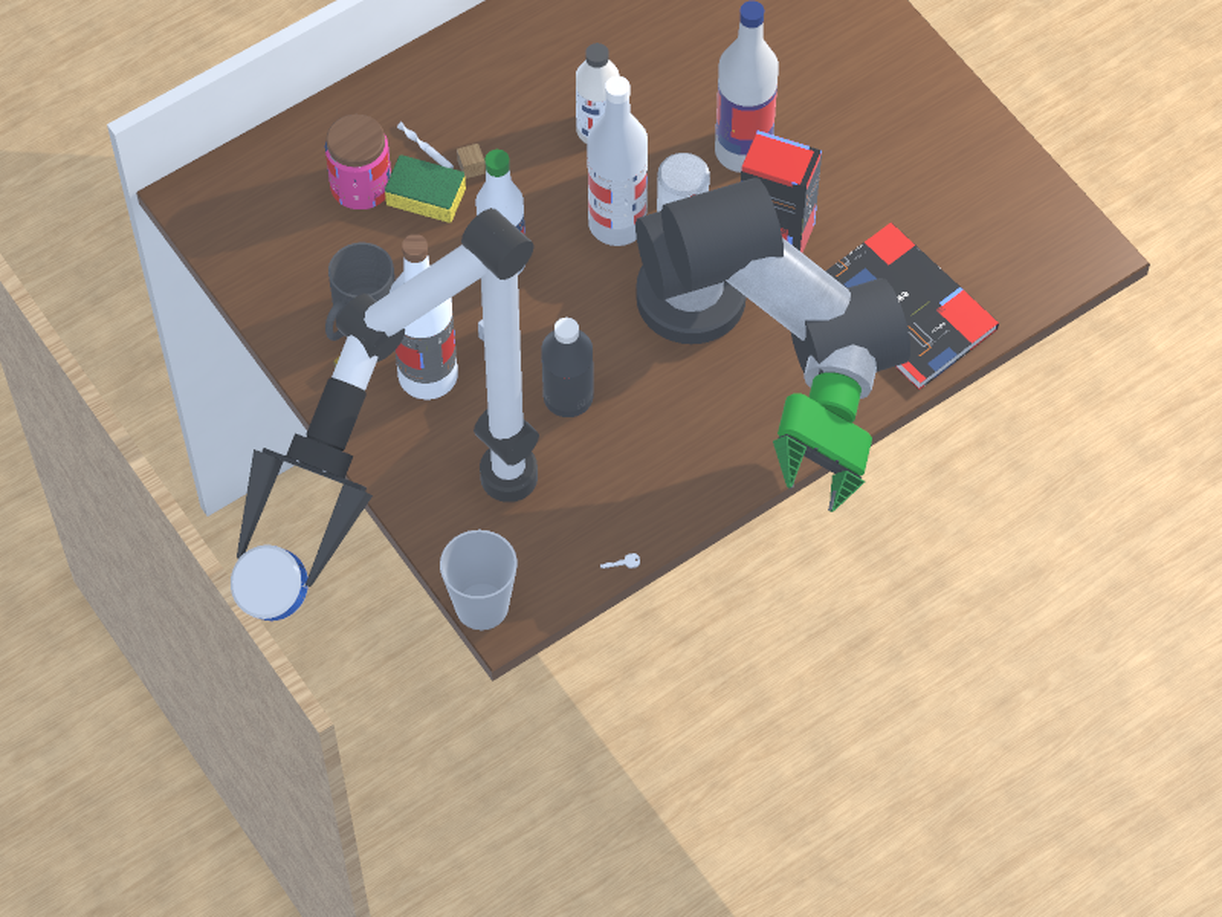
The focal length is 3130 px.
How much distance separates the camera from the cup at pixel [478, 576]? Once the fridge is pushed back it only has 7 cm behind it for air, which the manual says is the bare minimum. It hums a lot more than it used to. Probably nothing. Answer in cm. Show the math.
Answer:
Real size ≈ 12.1 cm
Edges: (478, 531), (478, 628)
Size in the image = 628 - 531 = 97 px
Depth = focal length × real size / size in the image = 3130 × 12.1 / 97 = 390.4 cm
